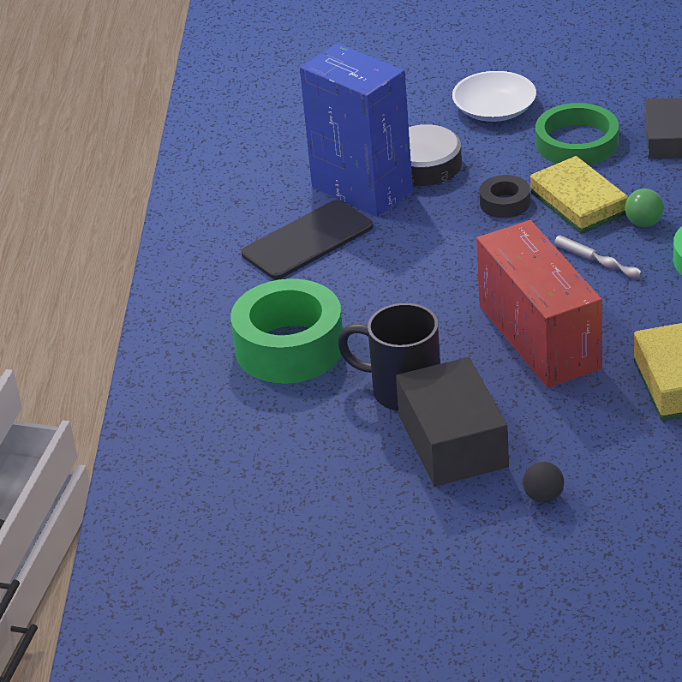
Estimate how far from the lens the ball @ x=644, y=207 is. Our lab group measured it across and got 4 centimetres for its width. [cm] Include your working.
Physical span ≈ 4.0 cm (given)
Opposite edges: (625, 207), (663, 207)
Apparent span = 663 − 625 = 38 px
Focal length ≈ 2210 px
Distance from the camera = focal length × physical span / apparent span = 2210 × 4.0 / 38 = 232.6 cm
